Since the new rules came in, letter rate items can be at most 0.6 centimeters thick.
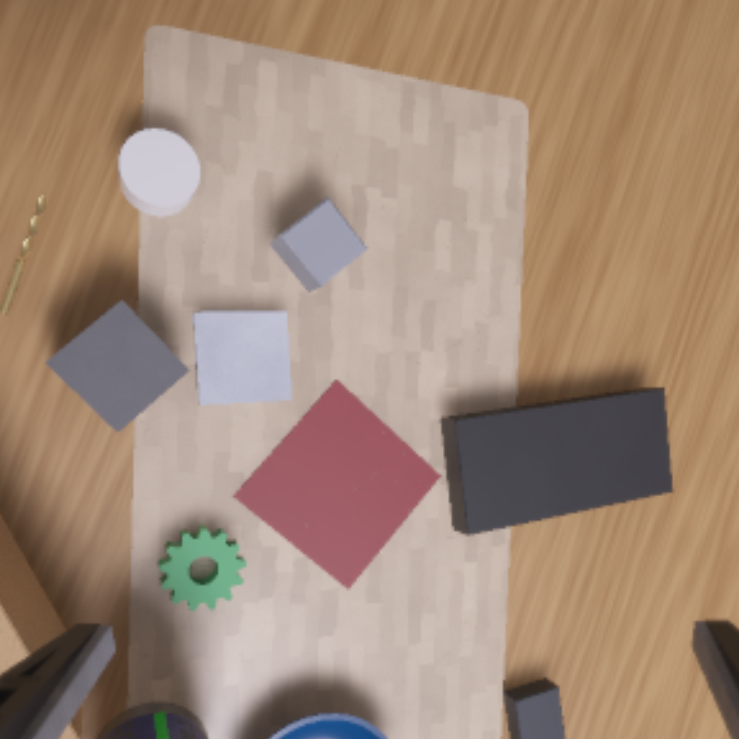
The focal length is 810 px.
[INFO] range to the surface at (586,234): 49.4 centimeters
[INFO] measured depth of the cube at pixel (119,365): 37.6 centimeters
